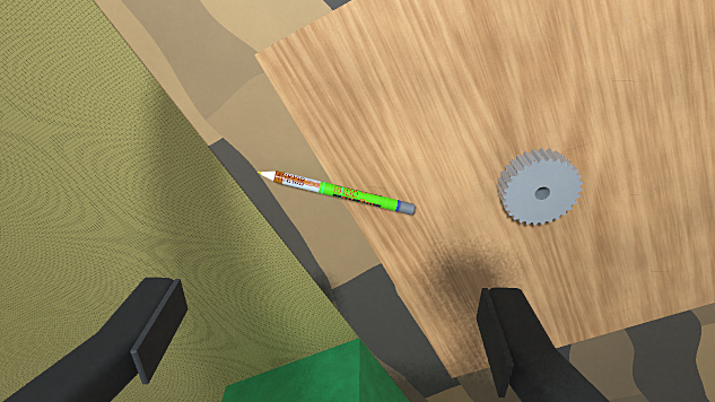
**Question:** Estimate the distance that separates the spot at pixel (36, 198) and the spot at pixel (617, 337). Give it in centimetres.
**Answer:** About 139.2cm apart.

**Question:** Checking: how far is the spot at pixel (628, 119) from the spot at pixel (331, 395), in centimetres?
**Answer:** About 125.8cm apart.

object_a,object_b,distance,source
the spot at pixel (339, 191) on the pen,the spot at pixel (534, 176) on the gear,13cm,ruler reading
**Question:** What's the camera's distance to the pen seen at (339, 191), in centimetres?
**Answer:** That's 29.6cm.

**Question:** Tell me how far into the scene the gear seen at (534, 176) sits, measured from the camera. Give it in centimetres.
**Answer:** 27.7cm from the camera.

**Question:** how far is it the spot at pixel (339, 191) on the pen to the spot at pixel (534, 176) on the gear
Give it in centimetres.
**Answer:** It comes to 13cm.

